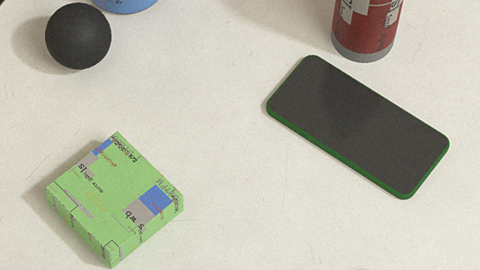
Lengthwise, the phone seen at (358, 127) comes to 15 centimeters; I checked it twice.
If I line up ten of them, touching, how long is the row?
150 centimeters
